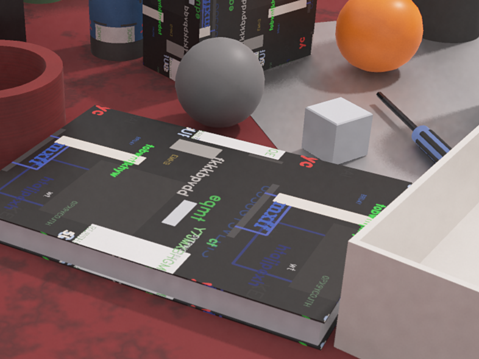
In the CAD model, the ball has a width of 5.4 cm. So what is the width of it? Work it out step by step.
Real size = 5.4 cm (as stated)
There's nothing to calculate: the width is 5.4 cm.
